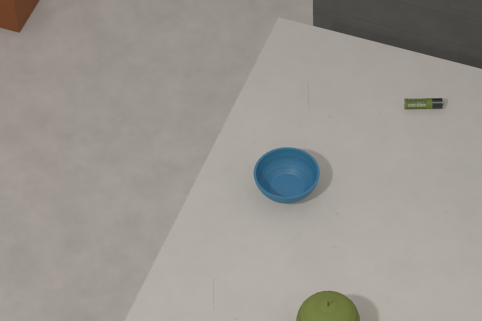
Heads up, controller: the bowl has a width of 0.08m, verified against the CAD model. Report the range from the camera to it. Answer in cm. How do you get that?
Real size ≈ 8.0 cm (given)
Edge pixels: (253, 175), (319, 175)
Size in pixels = 319 - 253 = 66 px
Focal length ≈ 1960 px
Depth = focal length · real size / size in pixels = 1960 · 8.0 / 66 = 237.6 cm
